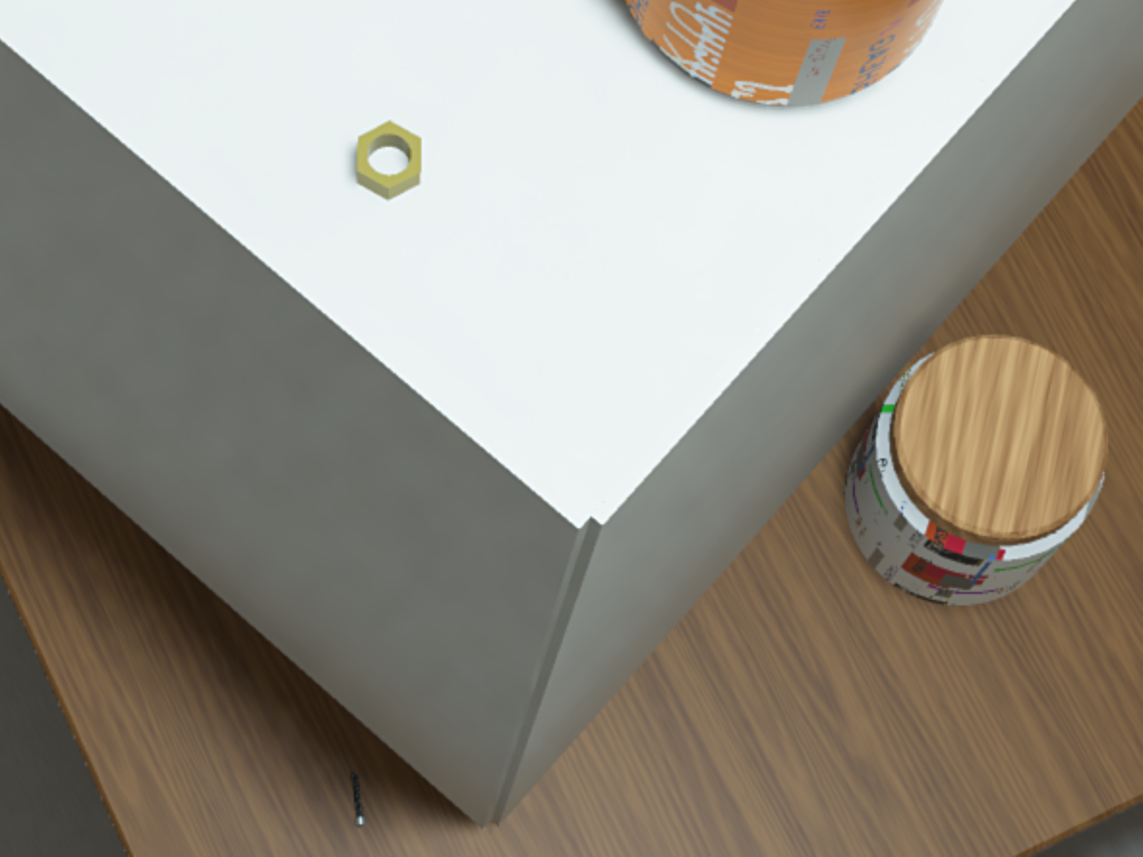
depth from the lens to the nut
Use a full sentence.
The camera is separated from the nut by 29 in.

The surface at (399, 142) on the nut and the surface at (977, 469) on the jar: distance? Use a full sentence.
Taking depth into account, the surface at (399, 142) on the nut and the surface at (977, 469) on the jar are 16 in apart.

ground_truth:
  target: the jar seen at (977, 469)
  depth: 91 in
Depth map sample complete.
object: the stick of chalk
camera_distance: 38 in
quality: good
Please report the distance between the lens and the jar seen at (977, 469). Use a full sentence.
The distance between the lens and the jar seen at (977, 469) is 91 in.

